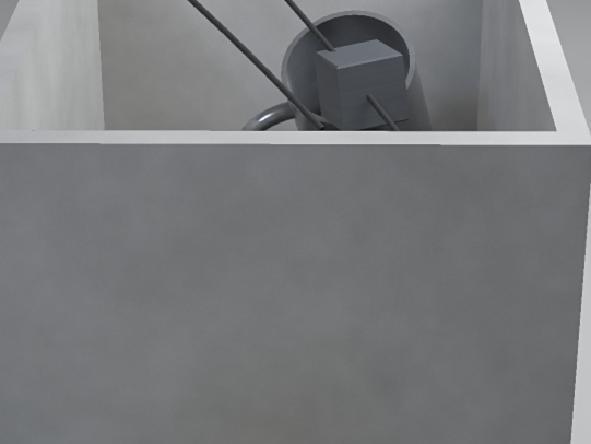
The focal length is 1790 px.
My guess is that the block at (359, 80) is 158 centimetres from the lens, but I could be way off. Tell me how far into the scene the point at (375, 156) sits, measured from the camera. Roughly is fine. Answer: Around 73 centimetres.
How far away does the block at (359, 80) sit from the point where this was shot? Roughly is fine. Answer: Around 90 centimetres.
